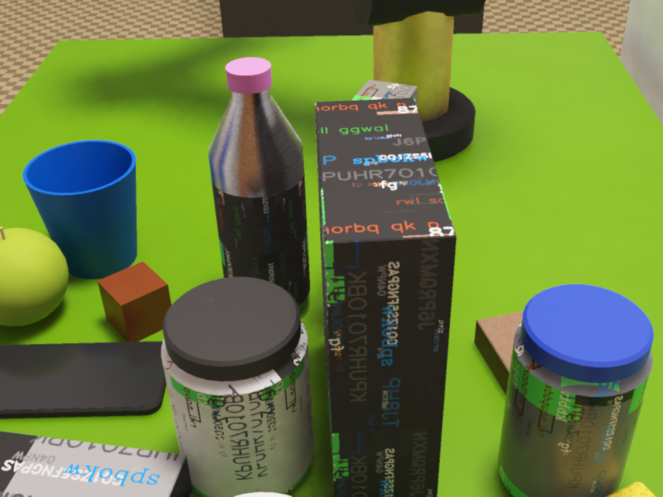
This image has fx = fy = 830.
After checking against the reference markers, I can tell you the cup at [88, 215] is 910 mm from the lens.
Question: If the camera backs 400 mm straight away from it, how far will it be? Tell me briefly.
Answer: It works out to 1310 mm.

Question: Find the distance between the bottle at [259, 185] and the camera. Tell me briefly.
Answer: That's 788 mm.

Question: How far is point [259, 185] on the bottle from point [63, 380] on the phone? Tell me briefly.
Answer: I get 277 mm.

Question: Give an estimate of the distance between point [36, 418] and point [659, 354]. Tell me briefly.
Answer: It comes to 624 mm.

